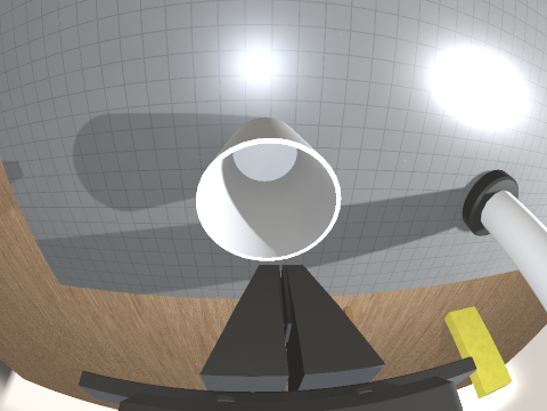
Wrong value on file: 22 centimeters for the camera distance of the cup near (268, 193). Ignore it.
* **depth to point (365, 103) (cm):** 22.8
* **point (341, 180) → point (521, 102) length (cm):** 24.7
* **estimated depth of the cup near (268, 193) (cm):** 24.8
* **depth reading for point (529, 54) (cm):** 19
